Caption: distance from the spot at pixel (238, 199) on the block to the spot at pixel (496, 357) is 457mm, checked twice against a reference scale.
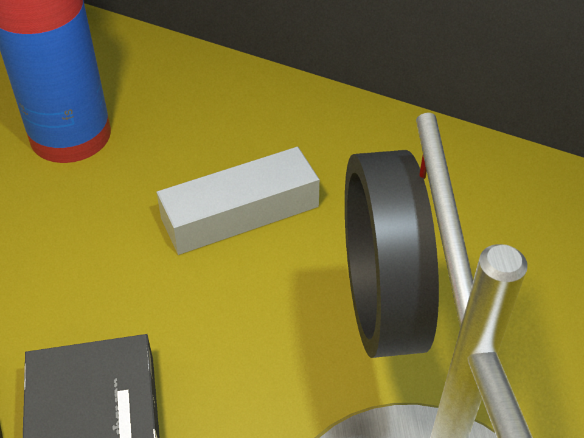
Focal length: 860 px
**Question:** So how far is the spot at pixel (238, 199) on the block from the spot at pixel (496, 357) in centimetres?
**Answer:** 45.7

